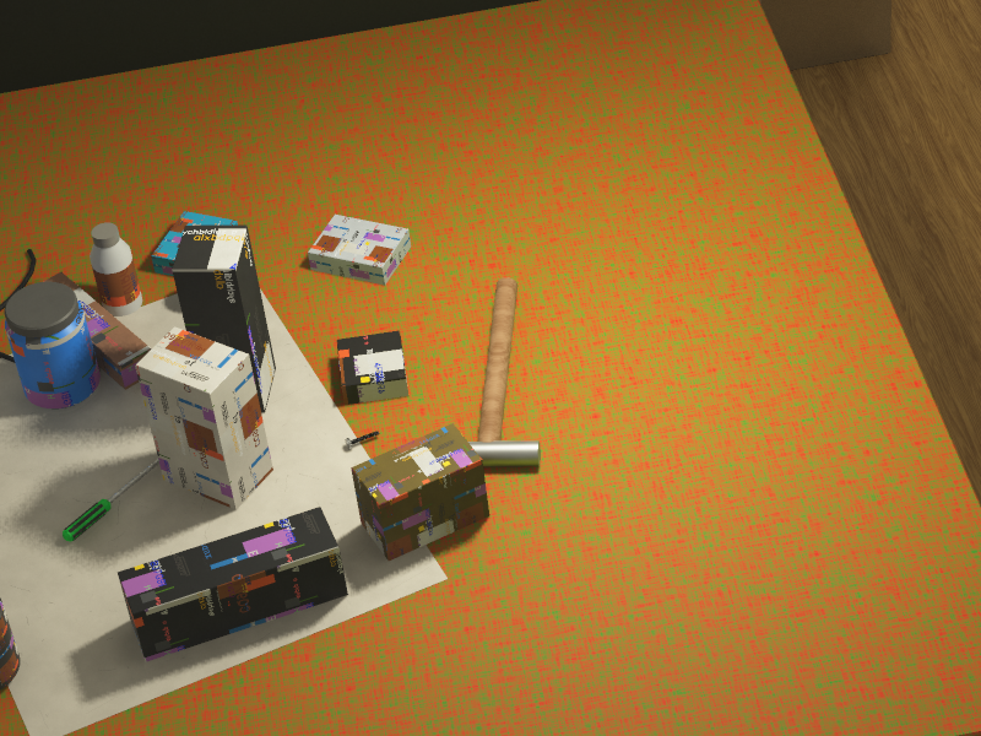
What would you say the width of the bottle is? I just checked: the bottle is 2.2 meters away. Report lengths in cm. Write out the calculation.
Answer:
Distance ≈ 220.0 cm (given)
Edges: (95, 274), (133, 264)
Size in the image = √((133 − 95)² + (274 − 264)²) = 39 px
Focal length ≈ 2570 px
True size = distance × size in the image ÷ focal length = 220.0 × 39 ÷ 2570 = 3.3 cm
